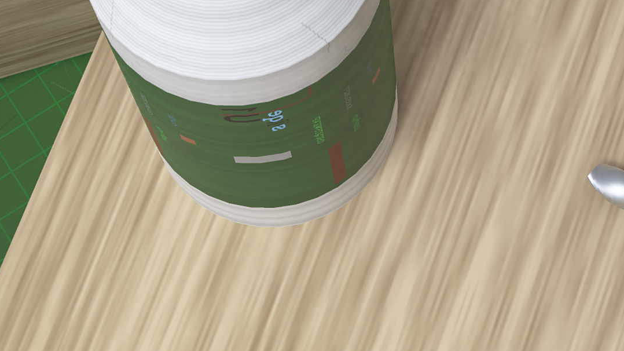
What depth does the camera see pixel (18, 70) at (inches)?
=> 29.3 inches
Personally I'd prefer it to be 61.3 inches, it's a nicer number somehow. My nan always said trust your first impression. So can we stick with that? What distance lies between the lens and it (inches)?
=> 29.3 inches
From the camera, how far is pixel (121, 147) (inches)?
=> 17.2 inches
